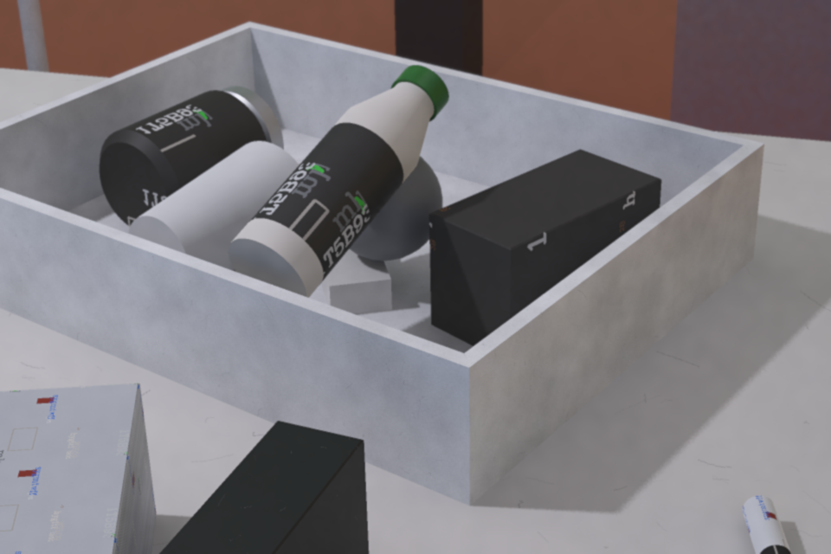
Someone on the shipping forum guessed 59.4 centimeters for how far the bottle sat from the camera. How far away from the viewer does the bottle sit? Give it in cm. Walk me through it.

True size ≈ 4.6 cm
Edge pixels: (312, 151), (379, 210)
Size in pixels = √((379 - 312)² + (210 - 151)²) = 89 px
Focal length ≈ 1510 px
Depth = focal length · true size / size in pixels = 1510 · 4.6 / 89 = 78.0 cm
